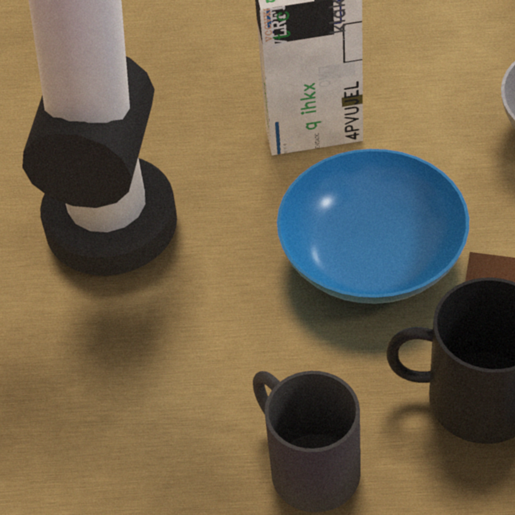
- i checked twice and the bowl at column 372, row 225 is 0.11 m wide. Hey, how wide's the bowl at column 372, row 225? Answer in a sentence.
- In reality, the bowl at column 372, row 225 is 0.11 m wide.
